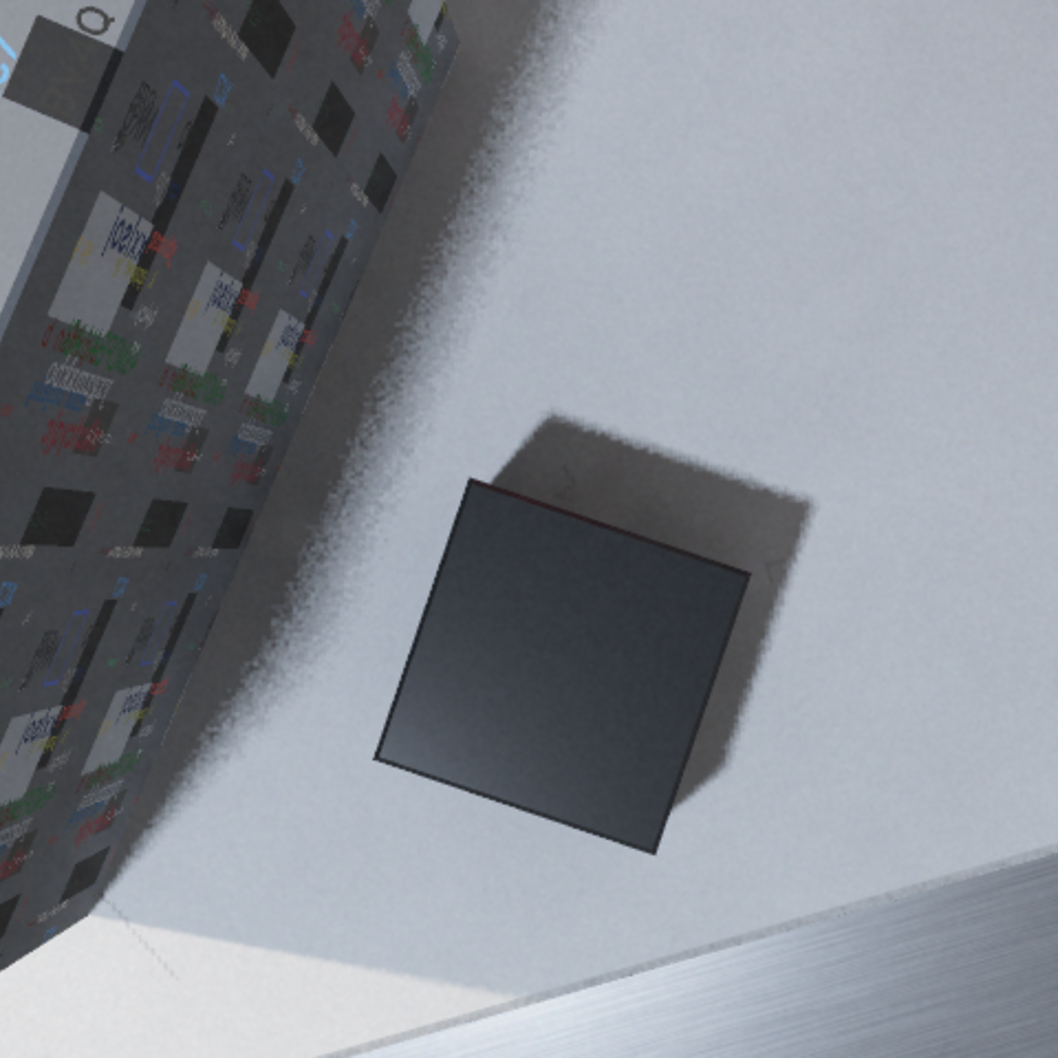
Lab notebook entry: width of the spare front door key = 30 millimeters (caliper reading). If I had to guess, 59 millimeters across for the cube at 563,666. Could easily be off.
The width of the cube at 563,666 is 44 millimeters.
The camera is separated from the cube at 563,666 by 385 millimeters.
